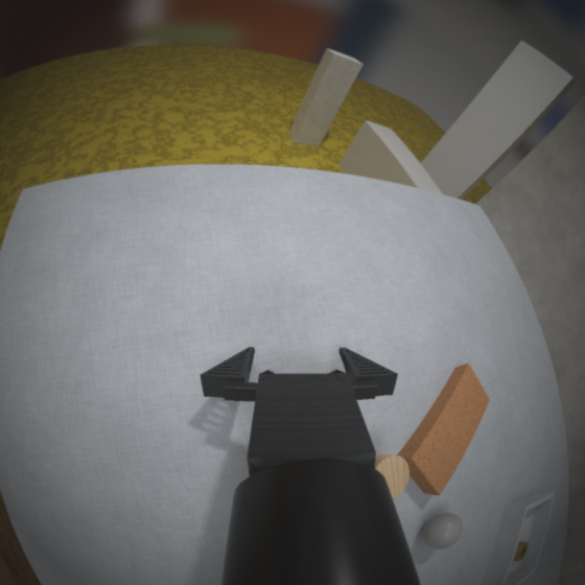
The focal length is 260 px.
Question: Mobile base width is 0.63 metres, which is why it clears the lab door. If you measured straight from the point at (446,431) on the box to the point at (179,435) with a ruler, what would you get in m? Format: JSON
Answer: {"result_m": 0.224}

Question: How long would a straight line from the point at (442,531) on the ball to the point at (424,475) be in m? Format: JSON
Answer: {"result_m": 0.064}

